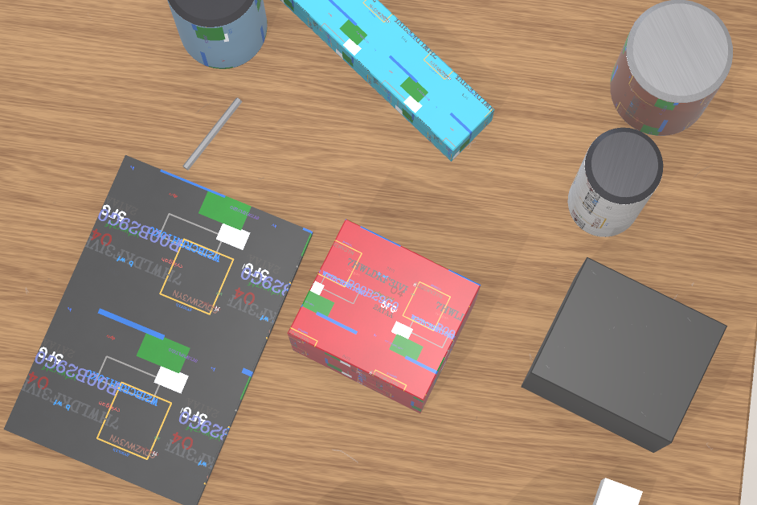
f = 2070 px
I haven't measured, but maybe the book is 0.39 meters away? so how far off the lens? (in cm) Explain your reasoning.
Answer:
True size: about 15.0 cm
Edge pixels: (65, 290), (254, 371)
Size in the image = sqrt((254 - 65)^2 + (371 - 290)^2) = 206 px
Depth = focal length * true size / size in the image = 2070 * 15.0 / 206 = 150.7 cm
